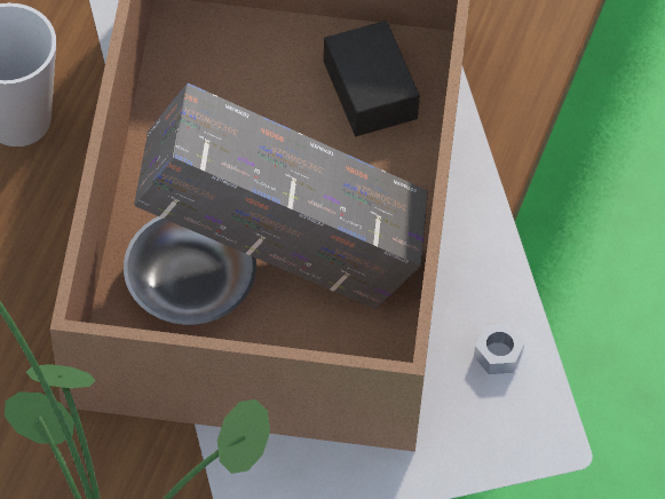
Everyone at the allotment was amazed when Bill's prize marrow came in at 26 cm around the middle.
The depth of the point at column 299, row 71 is 204 cm.
